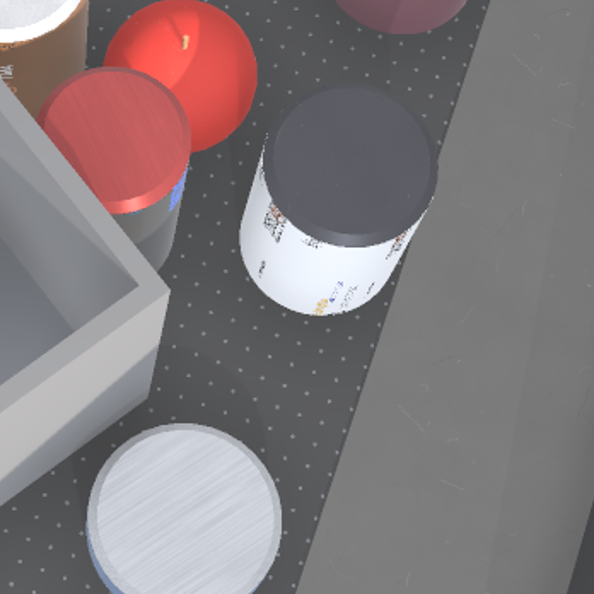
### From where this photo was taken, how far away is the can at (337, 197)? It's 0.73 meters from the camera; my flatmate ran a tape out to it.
0.73 meters

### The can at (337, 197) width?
0.062 meters

